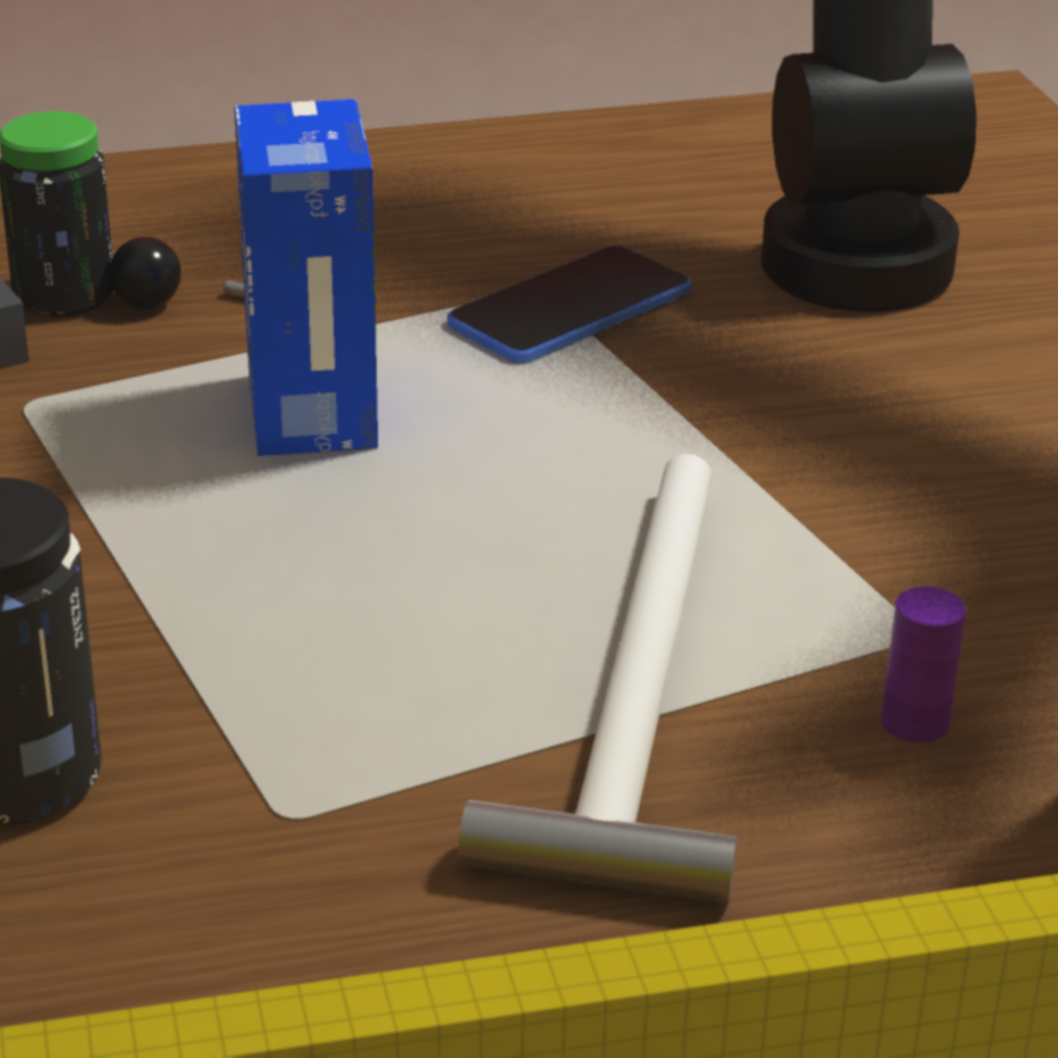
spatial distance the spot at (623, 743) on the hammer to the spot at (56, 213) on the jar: 53.3 cm
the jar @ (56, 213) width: 6 cm
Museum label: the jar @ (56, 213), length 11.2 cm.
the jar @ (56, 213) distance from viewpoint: 126.6 cm
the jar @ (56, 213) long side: 11.2 cm
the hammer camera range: 93.1 cm
